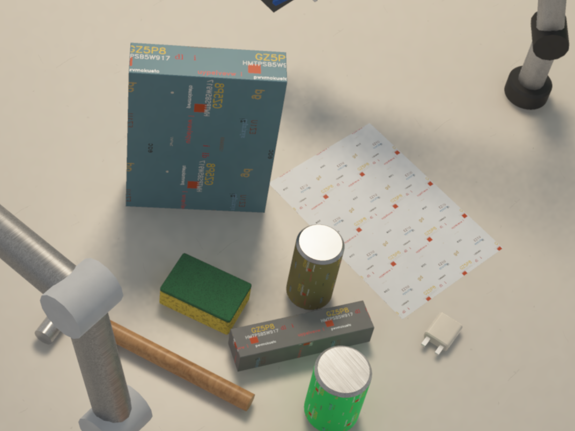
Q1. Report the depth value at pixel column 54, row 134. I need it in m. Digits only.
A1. 1.87

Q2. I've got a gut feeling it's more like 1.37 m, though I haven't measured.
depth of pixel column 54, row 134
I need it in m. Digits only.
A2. 1.87

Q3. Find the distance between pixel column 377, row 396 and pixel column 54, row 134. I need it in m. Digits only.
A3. 0.63

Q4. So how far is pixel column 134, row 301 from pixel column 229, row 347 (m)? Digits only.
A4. 0.15

